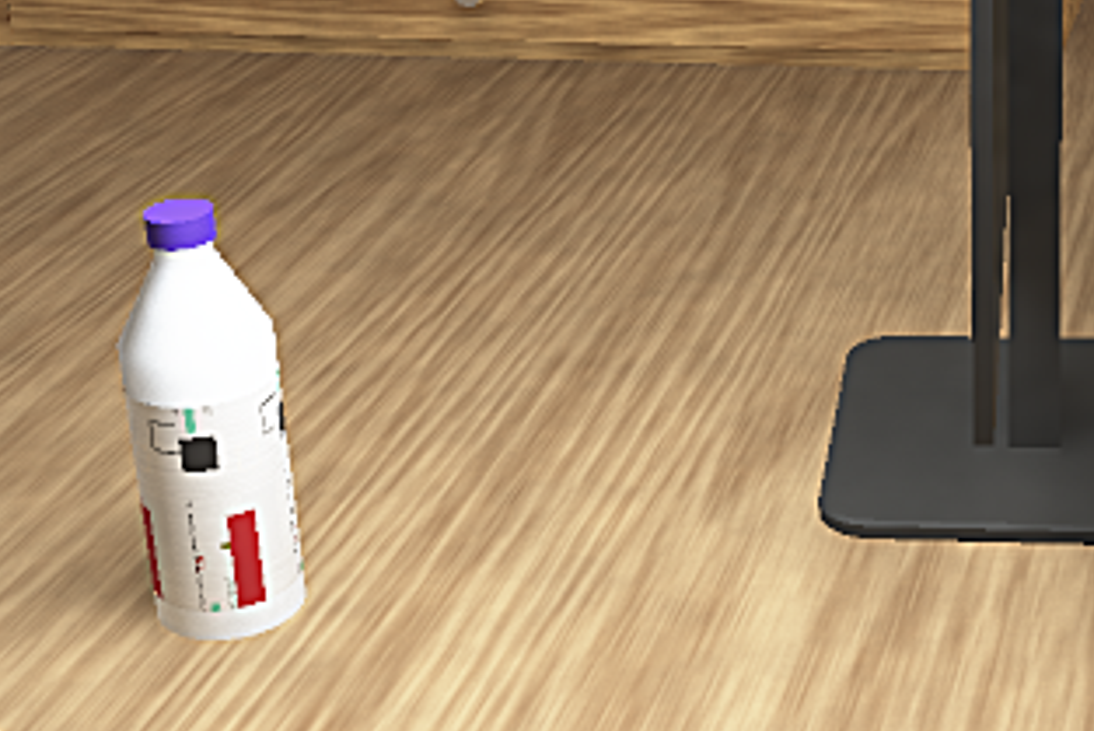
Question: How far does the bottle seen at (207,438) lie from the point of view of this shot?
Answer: 1029 mm.

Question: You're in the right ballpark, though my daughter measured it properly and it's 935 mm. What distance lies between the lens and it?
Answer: 935 mm.

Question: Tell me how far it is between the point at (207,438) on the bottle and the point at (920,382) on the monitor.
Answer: 370 mm.

